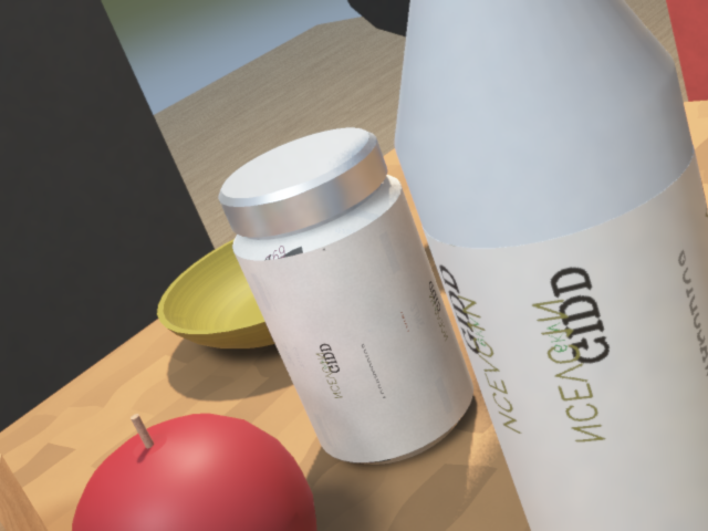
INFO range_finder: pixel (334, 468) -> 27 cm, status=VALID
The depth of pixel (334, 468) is 27 cm.
